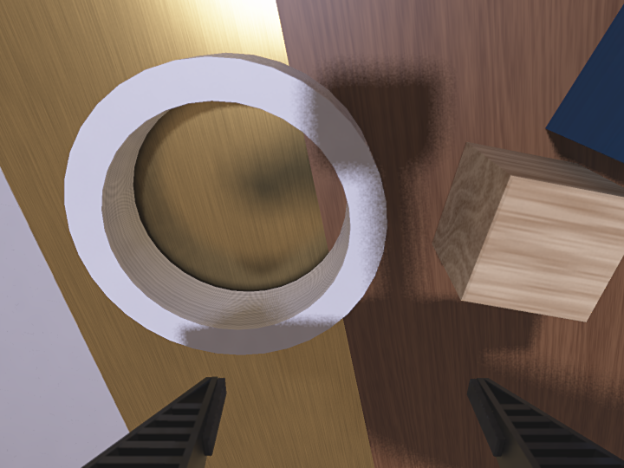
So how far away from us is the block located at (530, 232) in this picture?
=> About 11.5 cm.
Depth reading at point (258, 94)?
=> 11.6 cm or so.
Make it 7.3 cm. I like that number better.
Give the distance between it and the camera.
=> Its depth is about 11.6 cm.
